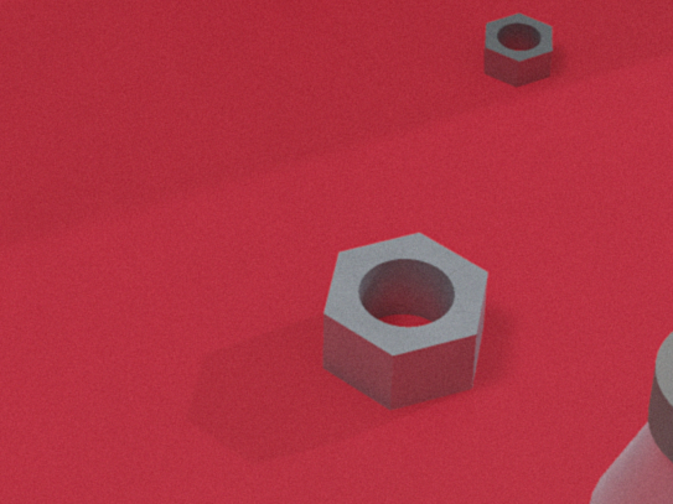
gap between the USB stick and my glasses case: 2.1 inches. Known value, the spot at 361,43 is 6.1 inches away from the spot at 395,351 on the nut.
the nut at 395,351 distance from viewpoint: 25 inches
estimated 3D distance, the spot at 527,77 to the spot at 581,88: 0.7 inches
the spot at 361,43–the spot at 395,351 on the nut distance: 6.1 inches
